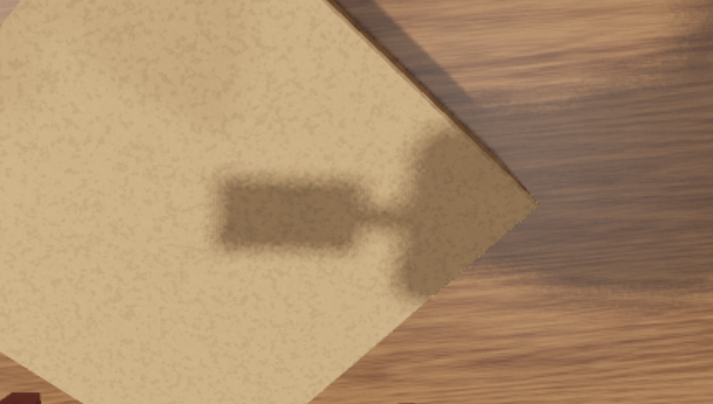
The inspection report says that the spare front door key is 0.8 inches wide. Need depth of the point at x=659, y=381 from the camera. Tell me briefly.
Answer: I'd estimate 11.3 inches.
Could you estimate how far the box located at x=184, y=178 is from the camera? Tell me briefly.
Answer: Roughly 7.9 inches.
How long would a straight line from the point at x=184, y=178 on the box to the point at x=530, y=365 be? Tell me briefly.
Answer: About 5.6 inches.
